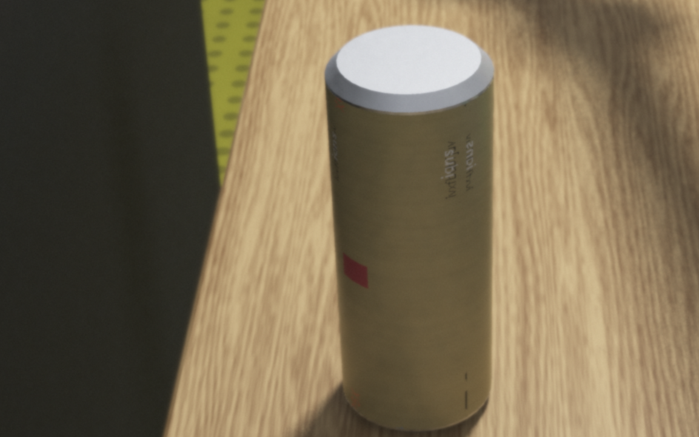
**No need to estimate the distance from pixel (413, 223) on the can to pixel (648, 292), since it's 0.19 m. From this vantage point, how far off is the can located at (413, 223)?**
0.618 m.

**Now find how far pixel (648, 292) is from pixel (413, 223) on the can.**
0.19 m.

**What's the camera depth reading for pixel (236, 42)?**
2.791 m.

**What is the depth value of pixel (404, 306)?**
0.641 m.

